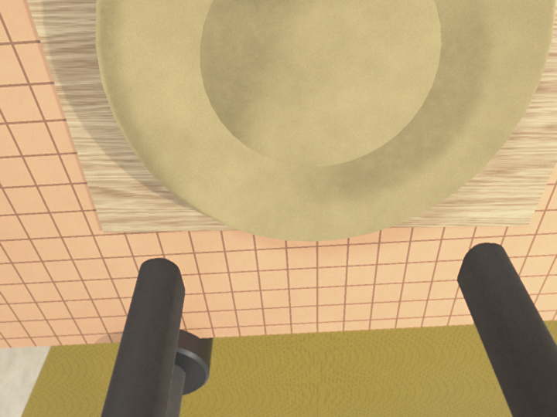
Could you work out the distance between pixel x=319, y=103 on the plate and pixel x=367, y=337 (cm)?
187.9 cm

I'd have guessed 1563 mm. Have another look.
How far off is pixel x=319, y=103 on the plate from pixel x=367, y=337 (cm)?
187.9 cm

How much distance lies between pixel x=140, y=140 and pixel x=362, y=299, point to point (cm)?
24.1 cm

